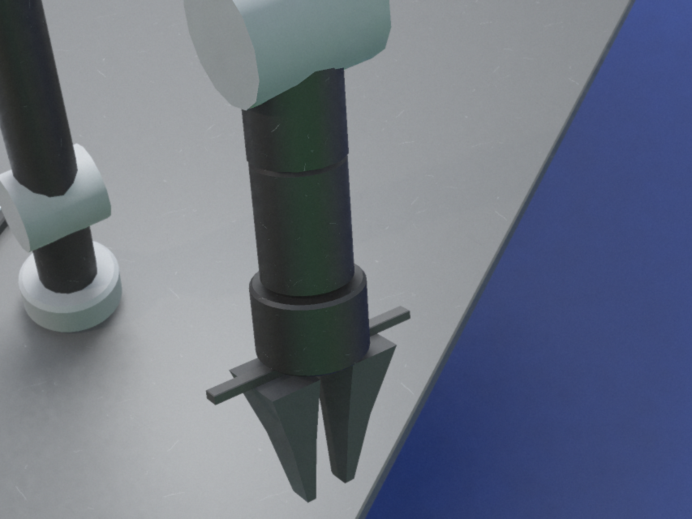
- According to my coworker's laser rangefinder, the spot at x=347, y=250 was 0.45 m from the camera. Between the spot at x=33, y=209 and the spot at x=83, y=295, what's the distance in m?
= 0.091
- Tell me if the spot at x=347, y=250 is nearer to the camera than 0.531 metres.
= Yes
